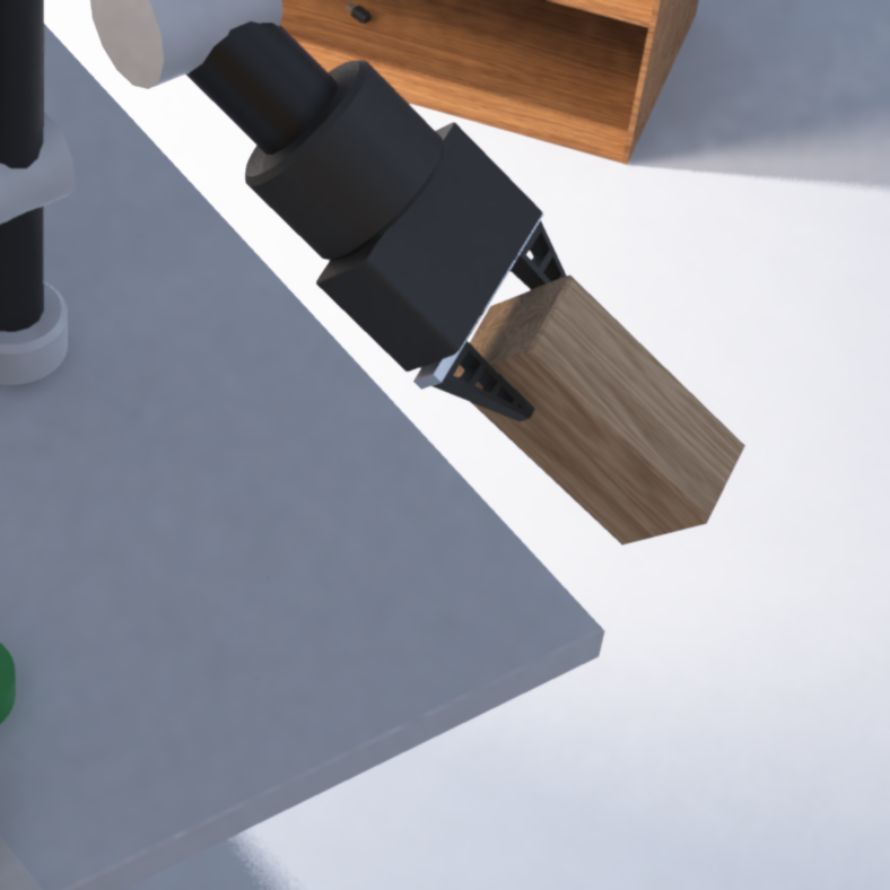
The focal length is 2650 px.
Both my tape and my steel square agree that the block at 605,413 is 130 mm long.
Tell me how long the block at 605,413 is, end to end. You said it's 130 mm.
